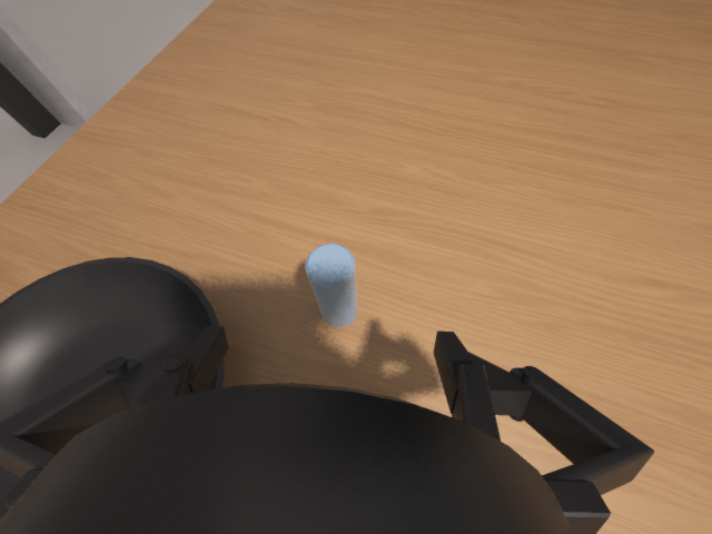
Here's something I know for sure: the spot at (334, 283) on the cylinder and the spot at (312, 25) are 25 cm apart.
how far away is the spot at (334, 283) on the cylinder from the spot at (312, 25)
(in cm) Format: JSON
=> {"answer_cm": 25}
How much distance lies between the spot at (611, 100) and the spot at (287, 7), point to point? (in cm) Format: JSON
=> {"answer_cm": 25.3}
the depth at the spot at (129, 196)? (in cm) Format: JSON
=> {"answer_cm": 17.7}
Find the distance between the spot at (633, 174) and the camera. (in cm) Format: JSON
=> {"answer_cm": 17.5}
